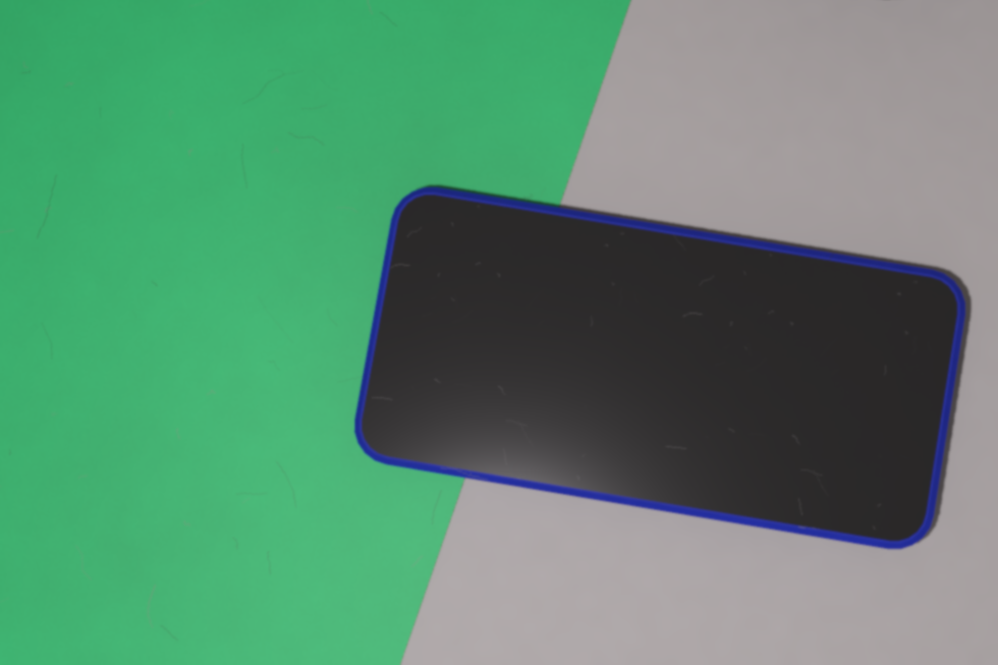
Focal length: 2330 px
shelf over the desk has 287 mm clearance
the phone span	141 mm.
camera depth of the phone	561 mm.
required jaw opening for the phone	68 mm.
